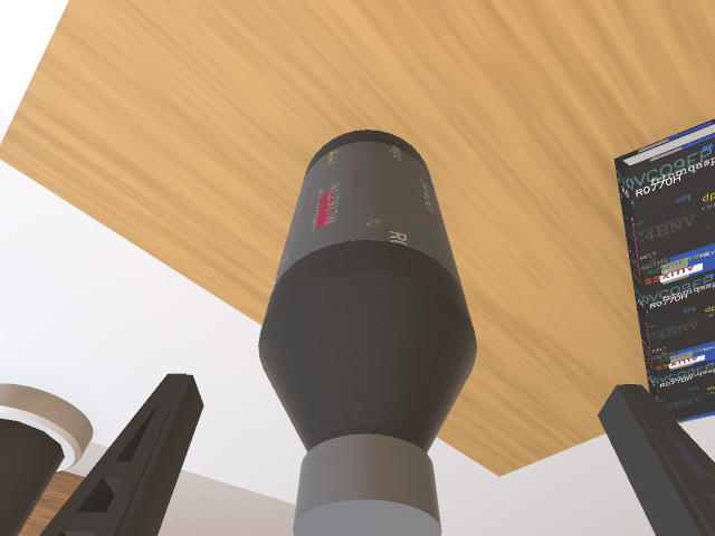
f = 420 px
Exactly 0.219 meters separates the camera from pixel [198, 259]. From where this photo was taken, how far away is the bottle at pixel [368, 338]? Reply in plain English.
It's 0.091 meters away.
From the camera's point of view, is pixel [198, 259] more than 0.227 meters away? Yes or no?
No.
